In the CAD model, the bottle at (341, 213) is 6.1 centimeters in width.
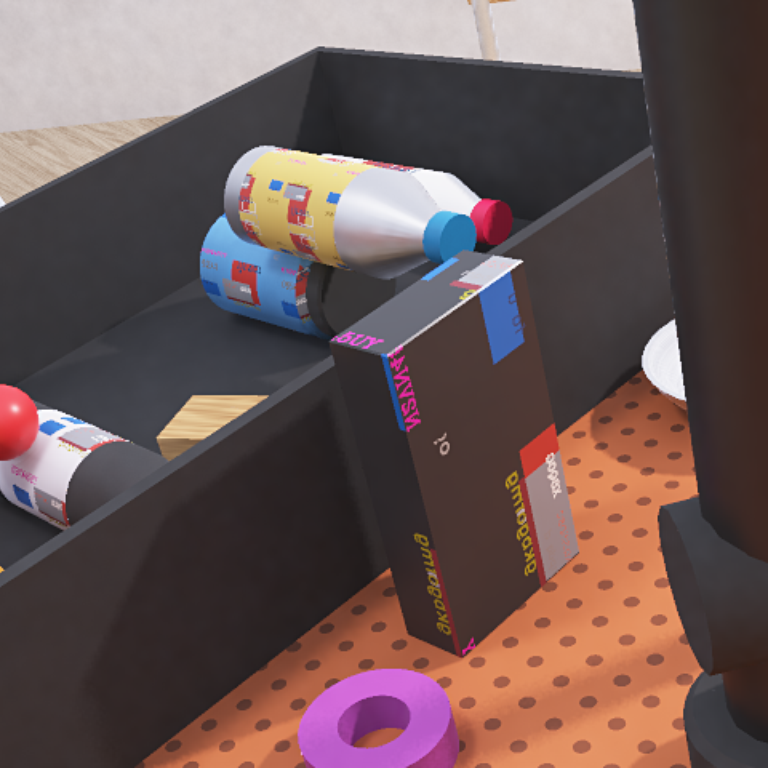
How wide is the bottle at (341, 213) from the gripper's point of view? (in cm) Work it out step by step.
Real size ≈ 6.1 cm (from the question)
No estimate is needed, so the answer is 6.1 cm.
